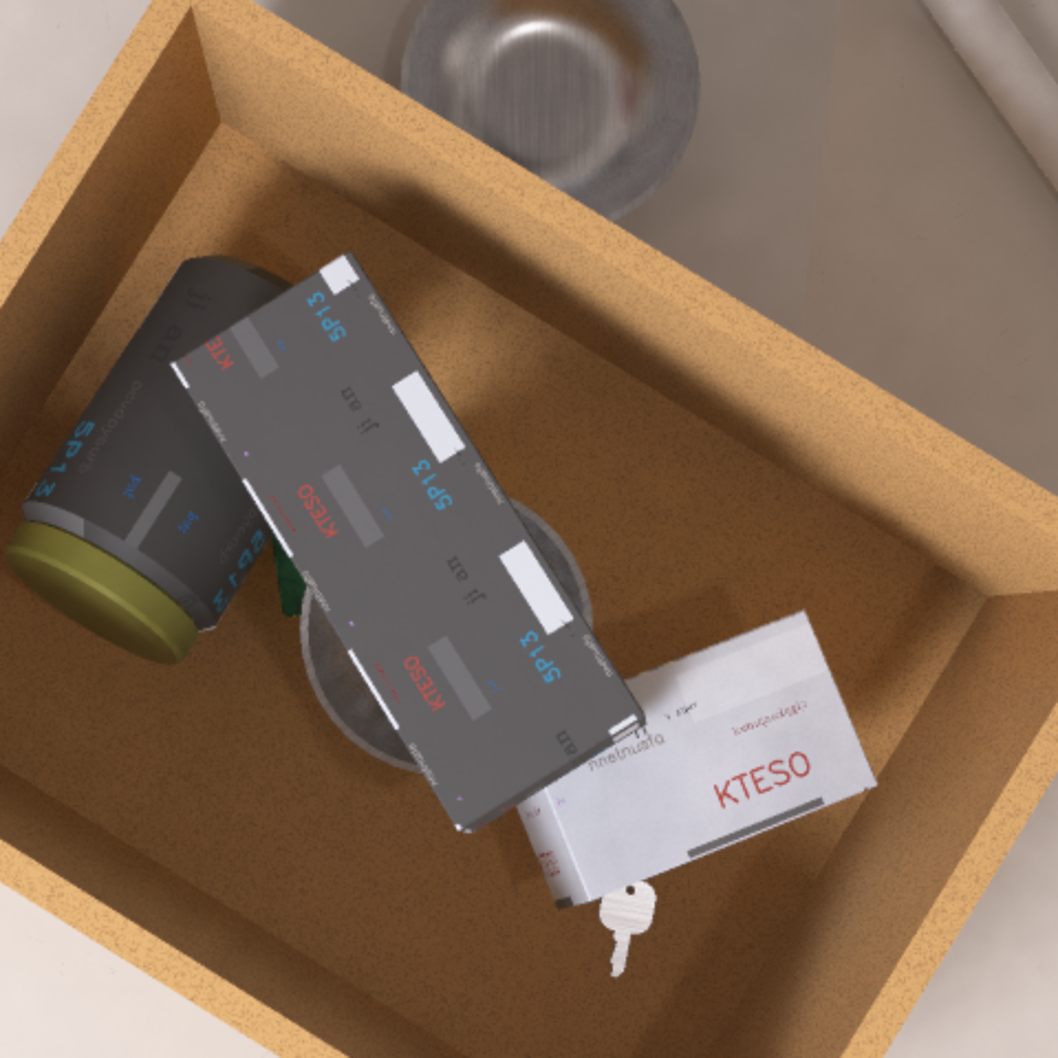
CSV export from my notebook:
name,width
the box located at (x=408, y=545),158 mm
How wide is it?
158 mm
